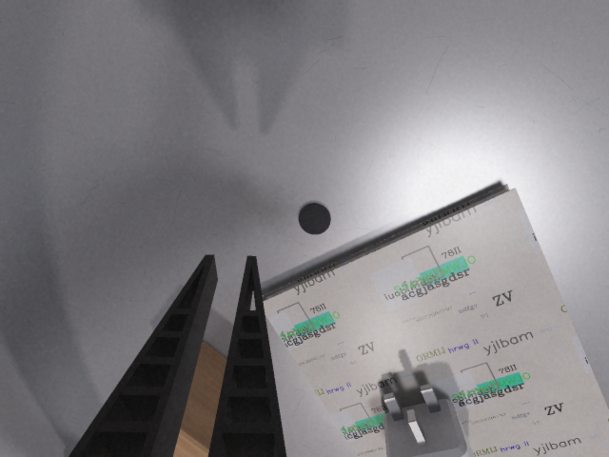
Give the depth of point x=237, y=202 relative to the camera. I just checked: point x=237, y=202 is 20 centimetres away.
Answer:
20 centimetres
